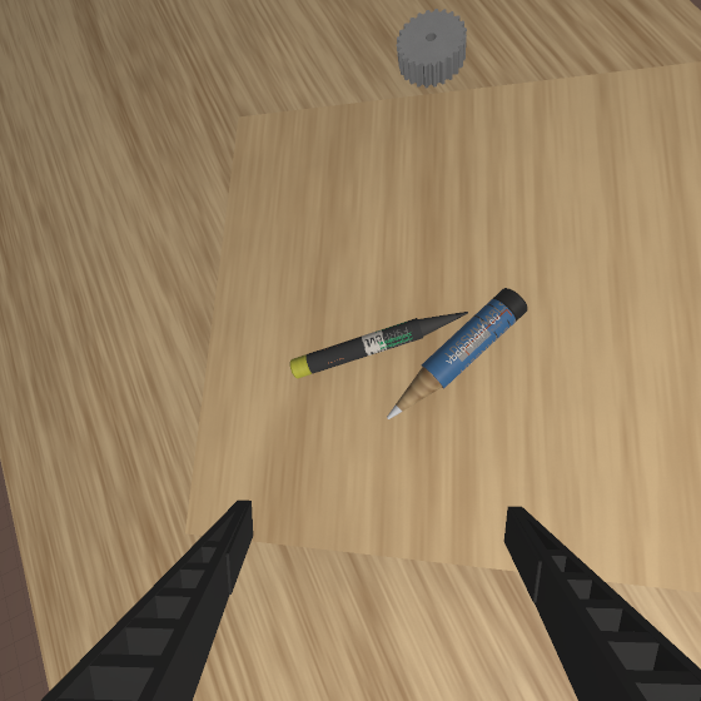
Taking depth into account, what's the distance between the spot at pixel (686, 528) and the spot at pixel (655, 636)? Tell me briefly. Roughly 157 millimeters in a straight line.
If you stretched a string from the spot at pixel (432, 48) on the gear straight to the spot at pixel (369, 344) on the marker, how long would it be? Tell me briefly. Somewhere around 202 millimeters.
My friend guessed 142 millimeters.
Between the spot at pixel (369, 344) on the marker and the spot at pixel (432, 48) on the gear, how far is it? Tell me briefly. Around 202 millimeters.
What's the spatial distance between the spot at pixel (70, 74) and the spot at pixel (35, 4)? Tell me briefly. It's about 108 millimeters.
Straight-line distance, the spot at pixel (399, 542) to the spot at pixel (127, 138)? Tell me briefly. About 362 millimeters apart.
